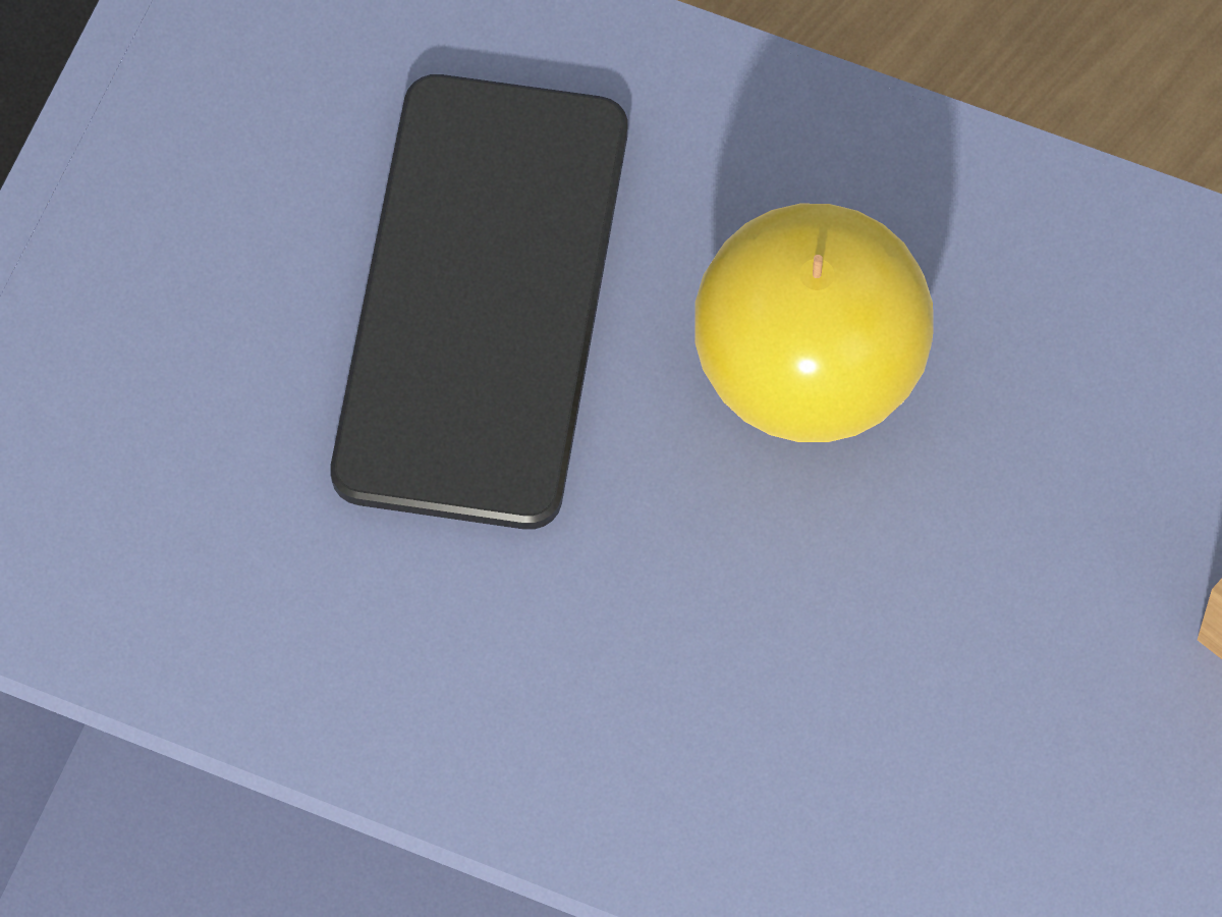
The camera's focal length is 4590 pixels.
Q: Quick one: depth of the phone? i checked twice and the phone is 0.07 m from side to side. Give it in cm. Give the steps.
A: Real size = 7.0 cm (given)
Opposite edges: (367, 280), (594, 321)
Size in pixels = √((594 − 367)² + (321 − 280)²) = 231 px
Depth = focal length × real size ÷ size in pixels = 4590 × 7.0 ÷ 231 = 139.1 cm
